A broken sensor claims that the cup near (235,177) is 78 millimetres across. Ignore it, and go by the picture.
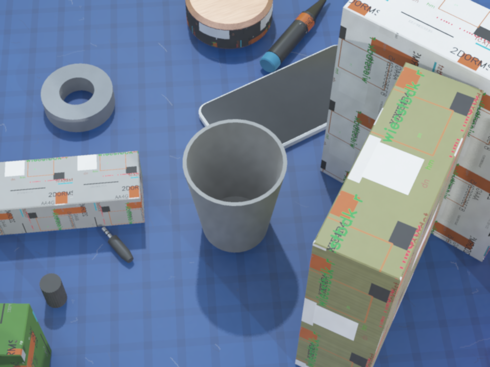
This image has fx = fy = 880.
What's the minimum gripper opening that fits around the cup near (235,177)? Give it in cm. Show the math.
Distance: about 67.1 cm
Edge pixels: (193, 199), (286, 167)
Apparent span = sqrt((286 - 193)^2 + (199 - 167)^2) = 98 px
Physical span = distance * apparent span / focal length = 67.1 * 98 / 880 = 7.5 cm
